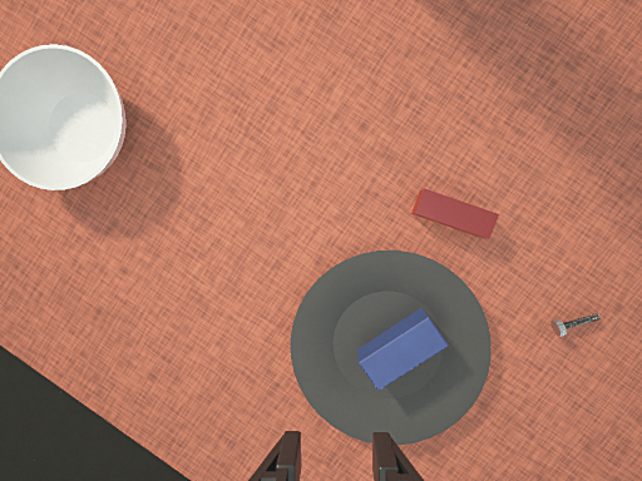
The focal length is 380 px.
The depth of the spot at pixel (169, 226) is 14 inches.
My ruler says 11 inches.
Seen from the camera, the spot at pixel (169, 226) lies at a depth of 11 inches.
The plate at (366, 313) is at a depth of 11 inches.
